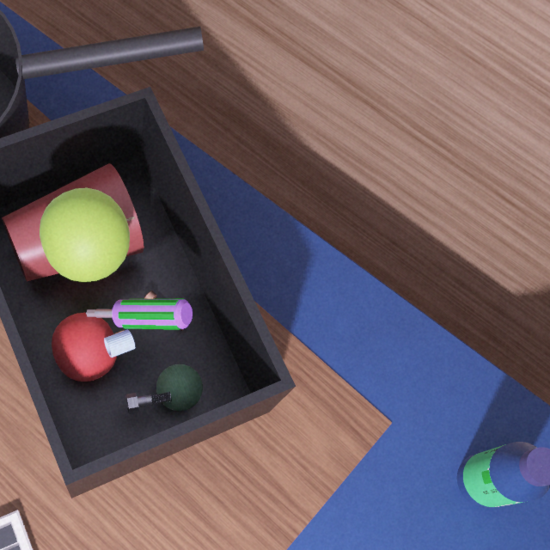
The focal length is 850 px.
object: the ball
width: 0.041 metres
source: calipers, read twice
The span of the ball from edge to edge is 0.041 metres.
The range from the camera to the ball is 0.761 metres.
